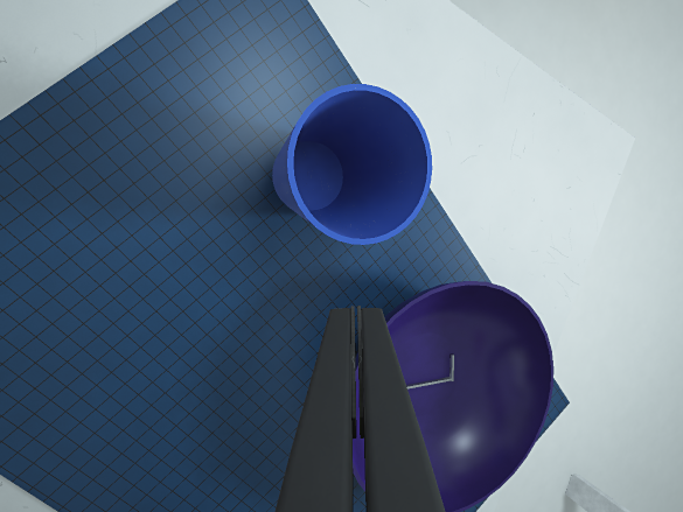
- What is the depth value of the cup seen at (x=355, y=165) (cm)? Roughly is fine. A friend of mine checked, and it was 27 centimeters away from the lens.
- 27 centimeters
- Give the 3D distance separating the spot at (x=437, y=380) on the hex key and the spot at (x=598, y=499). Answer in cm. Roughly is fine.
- roughly 175 centimeters
